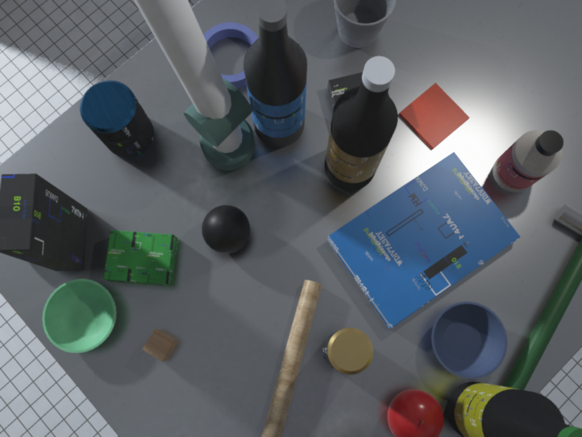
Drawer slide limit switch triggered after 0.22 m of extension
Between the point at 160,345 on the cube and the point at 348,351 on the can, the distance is 0.26 m.
